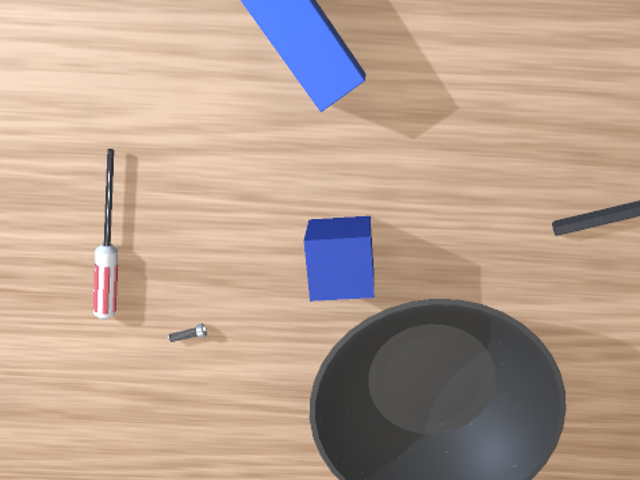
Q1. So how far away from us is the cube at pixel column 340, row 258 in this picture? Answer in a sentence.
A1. The depth of the cube at pixel column 340, row 258 is 13.8 inches.

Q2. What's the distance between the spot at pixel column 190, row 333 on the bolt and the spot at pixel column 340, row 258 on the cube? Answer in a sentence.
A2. The Euclidean distance from the spot at pixel column 190, row 333 on the bolt to the spot at pixel column 340, row 258 on the cube measures 4 inches.

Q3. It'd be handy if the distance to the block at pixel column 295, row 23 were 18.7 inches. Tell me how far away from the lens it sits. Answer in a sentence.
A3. Measured from the camera, the block at pixel column 295, row 23 is 12.6 inches away.

